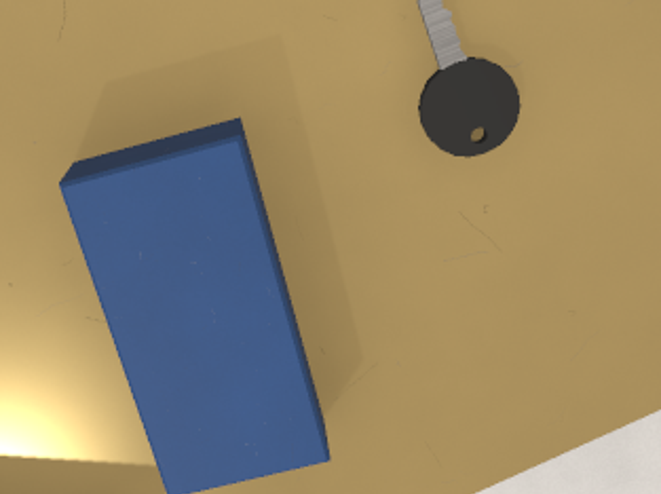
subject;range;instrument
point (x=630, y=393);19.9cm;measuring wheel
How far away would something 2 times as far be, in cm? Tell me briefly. That would be 39.8cm.
